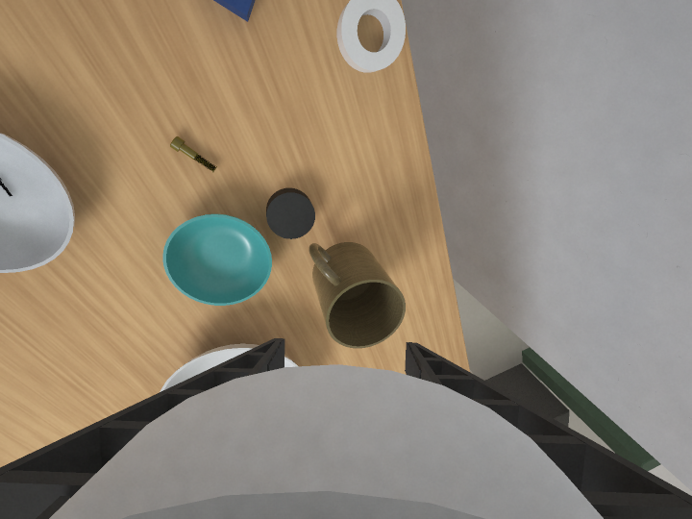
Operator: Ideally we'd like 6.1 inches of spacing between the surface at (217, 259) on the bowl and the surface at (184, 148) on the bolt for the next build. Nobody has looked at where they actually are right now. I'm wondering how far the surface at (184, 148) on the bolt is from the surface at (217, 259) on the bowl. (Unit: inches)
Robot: 4.8 inches
